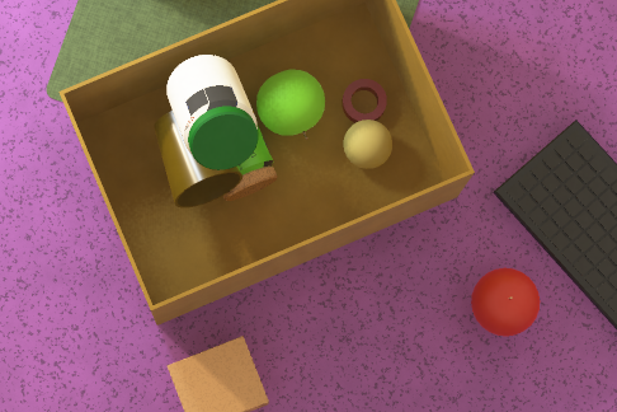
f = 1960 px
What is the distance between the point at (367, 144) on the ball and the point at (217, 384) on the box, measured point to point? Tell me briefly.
1.1ft
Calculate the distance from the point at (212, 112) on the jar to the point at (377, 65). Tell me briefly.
They're about 1.1ft apart.
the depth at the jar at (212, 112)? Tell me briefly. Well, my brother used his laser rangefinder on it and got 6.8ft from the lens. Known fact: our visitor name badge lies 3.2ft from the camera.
6.8ft from the camera.
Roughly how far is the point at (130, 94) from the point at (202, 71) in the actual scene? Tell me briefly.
It comes to 0.6ft.
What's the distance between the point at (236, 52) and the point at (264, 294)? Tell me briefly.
Straight line: 0.9ft.
